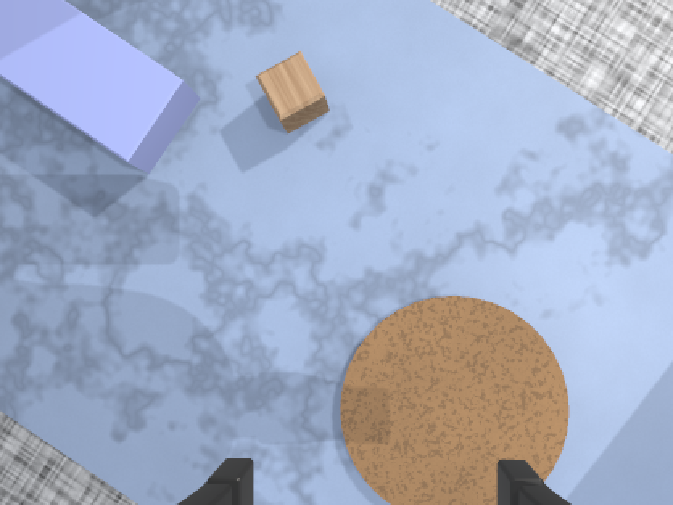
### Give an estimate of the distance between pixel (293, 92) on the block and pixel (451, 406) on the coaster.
142 millimeters

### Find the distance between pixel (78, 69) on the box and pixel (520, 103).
180 millimeters

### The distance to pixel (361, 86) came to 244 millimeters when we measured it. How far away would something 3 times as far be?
732 millimeters

